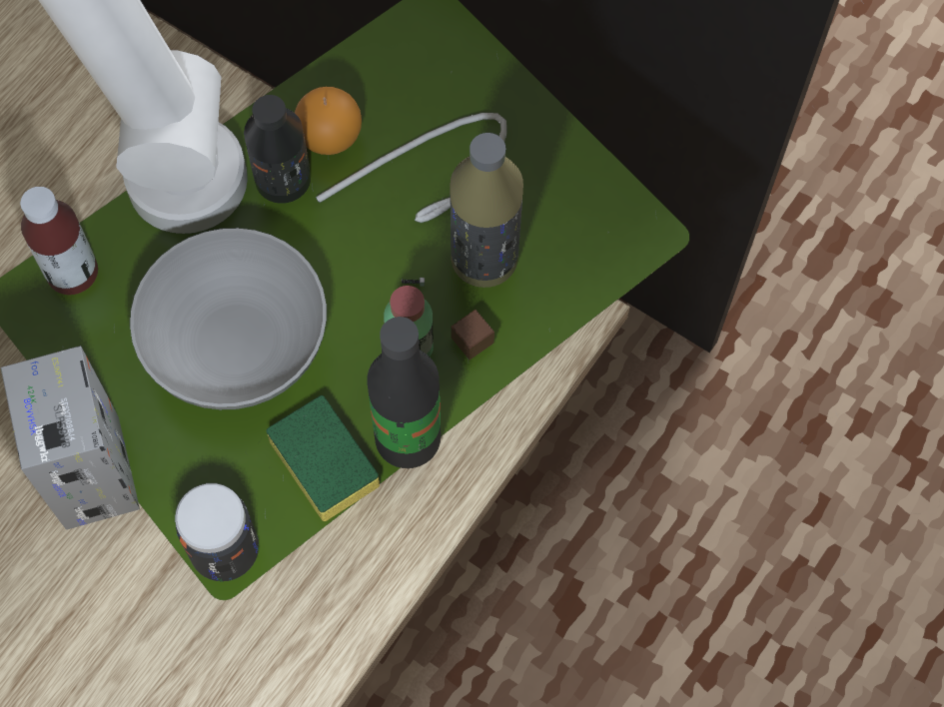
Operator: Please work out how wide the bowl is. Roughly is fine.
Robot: around 18 cm
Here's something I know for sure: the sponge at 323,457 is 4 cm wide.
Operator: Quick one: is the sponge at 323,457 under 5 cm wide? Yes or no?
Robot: yes
